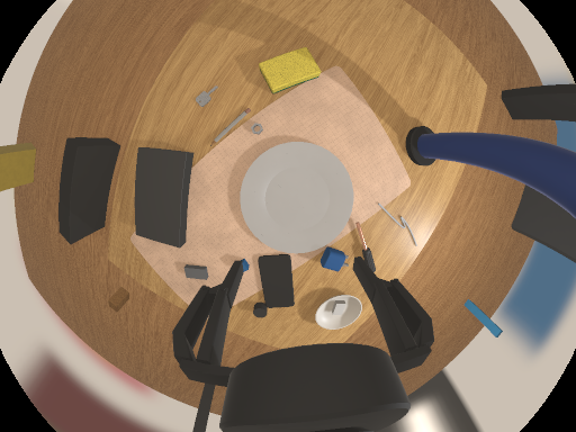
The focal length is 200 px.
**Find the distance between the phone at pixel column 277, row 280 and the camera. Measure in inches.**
16.7

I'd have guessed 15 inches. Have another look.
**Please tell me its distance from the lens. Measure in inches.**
16.7

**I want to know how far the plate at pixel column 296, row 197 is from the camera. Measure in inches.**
14.9

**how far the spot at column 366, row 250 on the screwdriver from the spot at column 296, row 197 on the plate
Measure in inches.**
7.6

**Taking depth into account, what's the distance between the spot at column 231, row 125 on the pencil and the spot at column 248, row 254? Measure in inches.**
10.5

